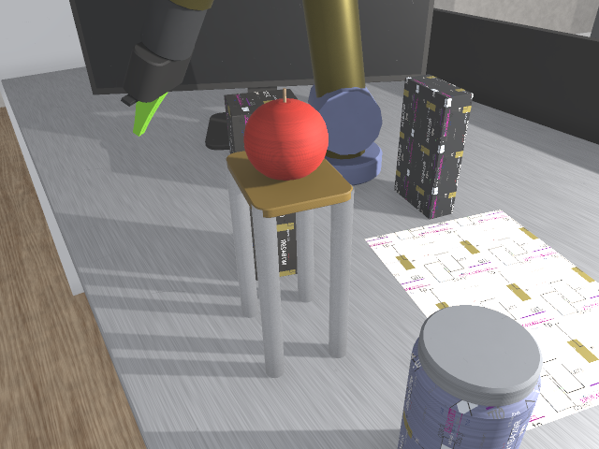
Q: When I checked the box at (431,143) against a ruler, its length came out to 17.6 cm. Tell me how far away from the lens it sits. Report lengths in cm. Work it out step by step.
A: Physical size = 17.6 cm (as stated)
Edges: (418, 210), (440, 79)
Size in pixels = sqrt((440 - 418)^2 + (210 - 79)^2) = 133 px
Focal length: about 490 px
Distance = focal length * physical size / size in pixels = 490 * 17.6 / 133 = 64.8 cm
